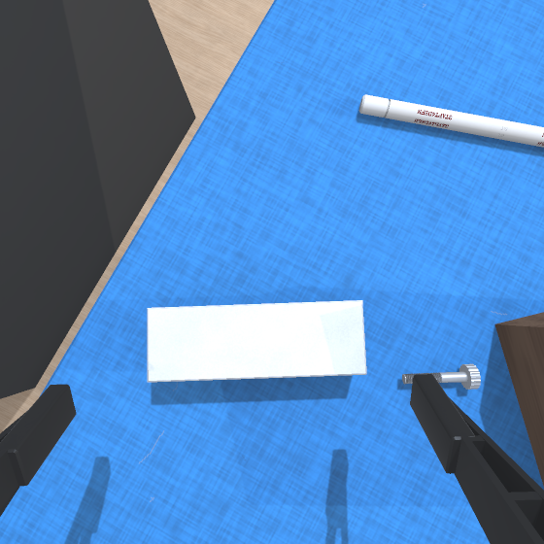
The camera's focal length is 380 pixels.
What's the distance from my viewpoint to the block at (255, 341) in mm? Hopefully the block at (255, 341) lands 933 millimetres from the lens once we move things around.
169

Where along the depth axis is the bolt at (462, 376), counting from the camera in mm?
184

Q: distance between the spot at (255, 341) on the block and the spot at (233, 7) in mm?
1141

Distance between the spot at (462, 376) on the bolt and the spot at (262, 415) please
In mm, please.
100

